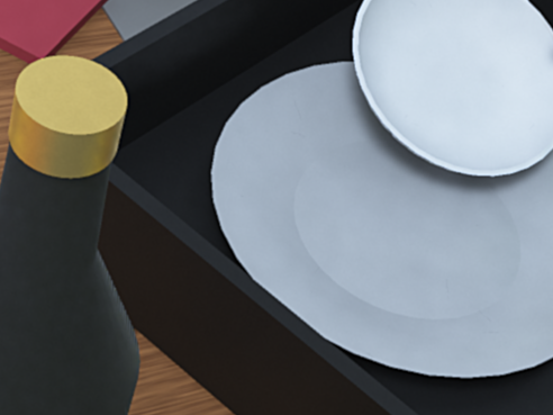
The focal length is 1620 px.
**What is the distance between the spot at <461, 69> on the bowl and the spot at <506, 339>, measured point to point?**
Going straight from the spot at <461, 69> on the bowl to the spot at <506, 339> covers 178 millimetres.

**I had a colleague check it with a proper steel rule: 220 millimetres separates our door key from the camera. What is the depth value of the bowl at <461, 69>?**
The distance between the lens and the bowl at <461, 69> is 906 millimetres.

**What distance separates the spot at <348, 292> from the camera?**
The camera sees the spot at <348, 292> at a depth of 808 millimetres.

